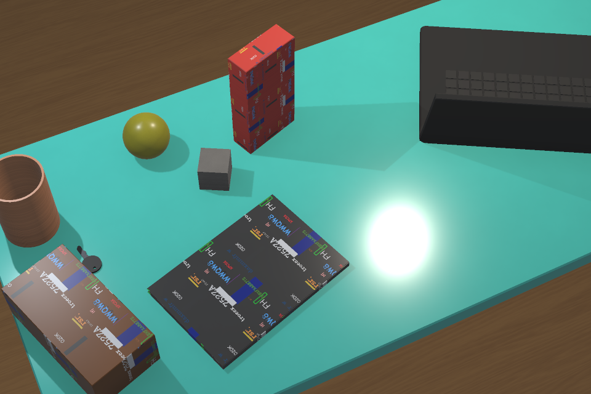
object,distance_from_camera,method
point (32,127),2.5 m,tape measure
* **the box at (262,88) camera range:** 1.33 m
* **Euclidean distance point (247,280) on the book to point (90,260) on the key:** 0.21 m
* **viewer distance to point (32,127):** 2.5 m
